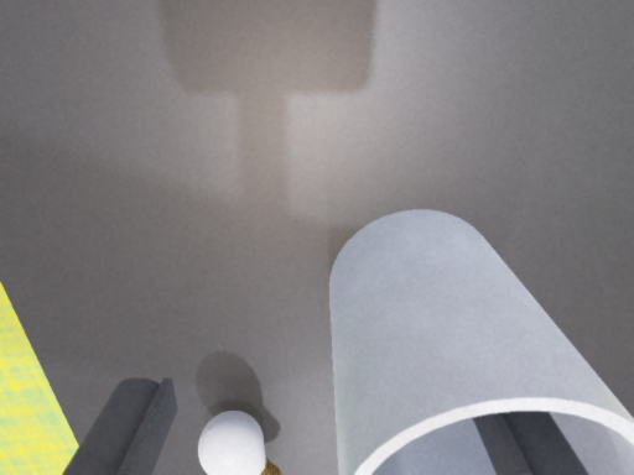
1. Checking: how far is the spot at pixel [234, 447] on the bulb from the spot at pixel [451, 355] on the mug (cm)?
Around 12.9 cm.
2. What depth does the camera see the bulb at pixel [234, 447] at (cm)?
The depth is 17.9 cm.
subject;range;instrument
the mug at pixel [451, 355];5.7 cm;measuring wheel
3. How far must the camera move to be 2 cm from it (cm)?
Going by the figure you gave, it's 3.7 cm.
